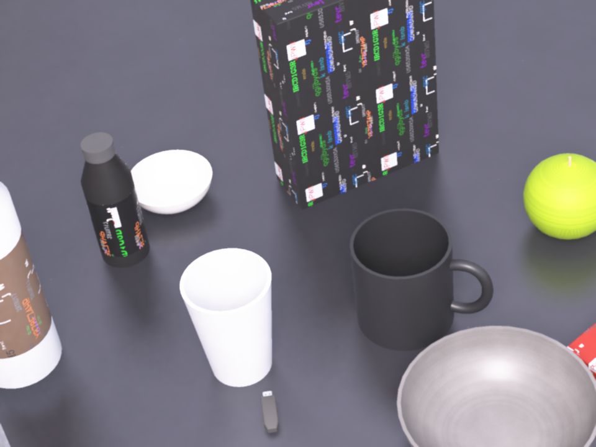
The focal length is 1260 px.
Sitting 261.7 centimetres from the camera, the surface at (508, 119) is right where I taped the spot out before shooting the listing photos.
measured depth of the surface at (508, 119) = 261.7 centimetres
